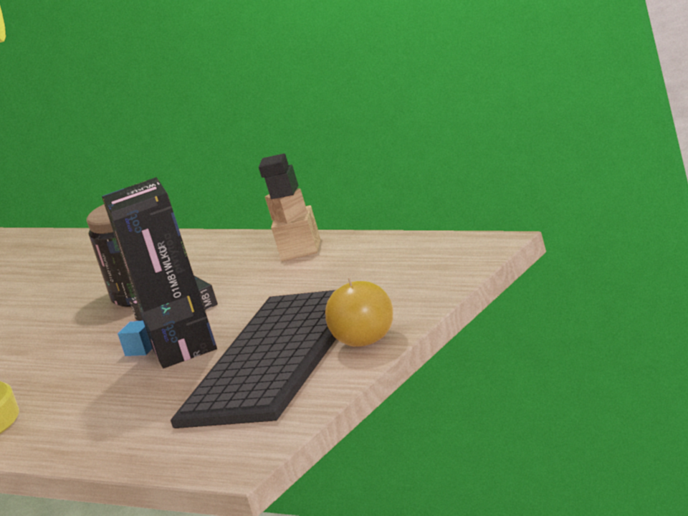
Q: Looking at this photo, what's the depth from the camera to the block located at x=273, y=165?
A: ~2.98 meters.
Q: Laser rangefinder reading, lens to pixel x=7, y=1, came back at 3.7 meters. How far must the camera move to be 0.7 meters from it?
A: 3 meters.
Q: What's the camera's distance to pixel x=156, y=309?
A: ~2.79 meters.
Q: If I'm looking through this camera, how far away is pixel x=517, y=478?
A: ~3.56 meters.
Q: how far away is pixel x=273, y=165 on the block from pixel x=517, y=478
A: ~0.8 meters.
